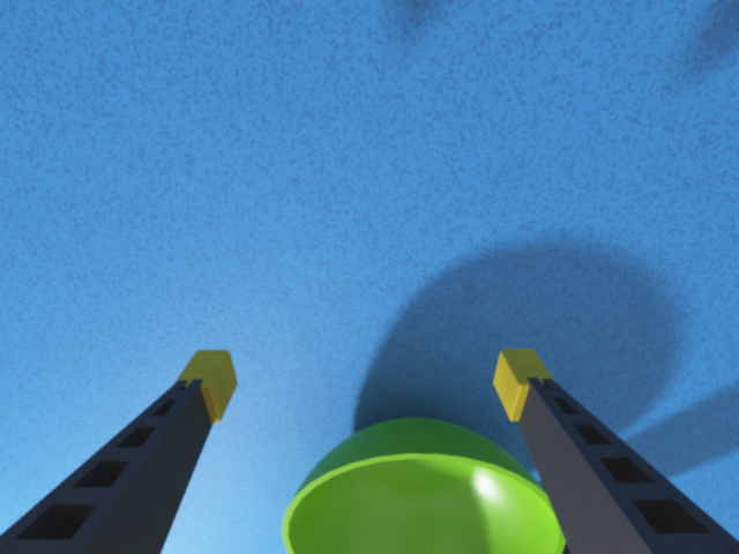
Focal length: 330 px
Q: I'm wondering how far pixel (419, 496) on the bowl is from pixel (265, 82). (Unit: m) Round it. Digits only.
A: 0.23
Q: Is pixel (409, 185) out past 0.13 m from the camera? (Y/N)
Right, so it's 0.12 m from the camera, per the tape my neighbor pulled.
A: N
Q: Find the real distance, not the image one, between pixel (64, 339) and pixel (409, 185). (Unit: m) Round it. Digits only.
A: 0.18
